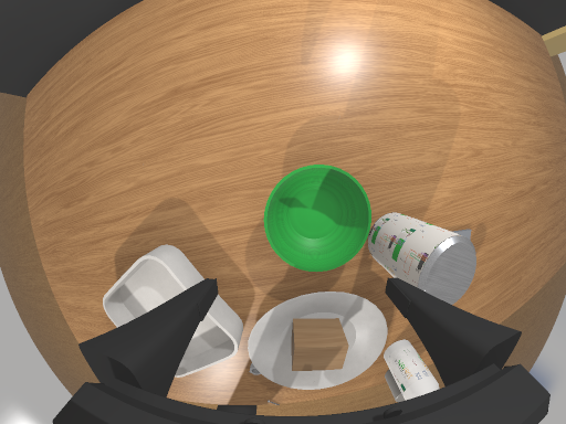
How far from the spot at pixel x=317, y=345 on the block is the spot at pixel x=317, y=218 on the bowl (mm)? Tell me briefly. About 145 millimetres.
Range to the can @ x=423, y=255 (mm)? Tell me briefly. 139 millimetres from the camera.
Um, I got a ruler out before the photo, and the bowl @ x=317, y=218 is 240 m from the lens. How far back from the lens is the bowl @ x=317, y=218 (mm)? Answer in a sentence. Roughly 245 millimetres. The 240 m figure must have the wrong number or unit.
